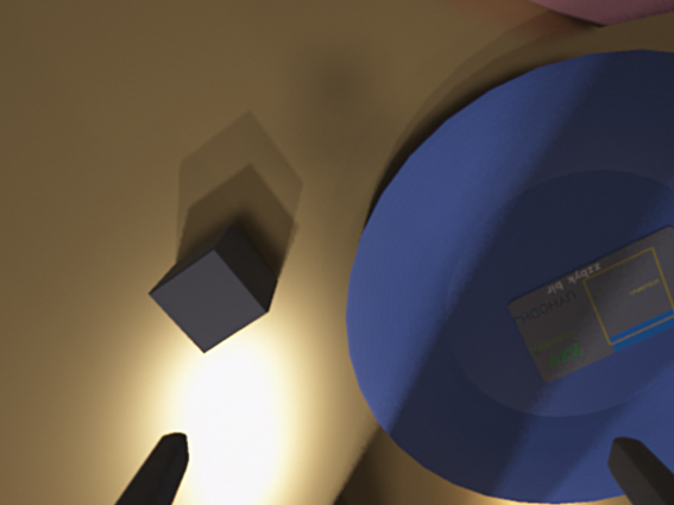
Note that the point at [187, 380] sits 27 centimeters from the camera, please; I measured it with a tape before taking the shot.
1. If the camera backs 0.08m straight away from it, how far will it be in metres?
It works out to 0.35m.
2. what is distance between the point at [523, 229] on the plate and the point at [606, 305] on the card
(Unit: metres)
Going straight from the point at [523, 229] on the plate to the point at [606, 305] on the card covers 0.065m.
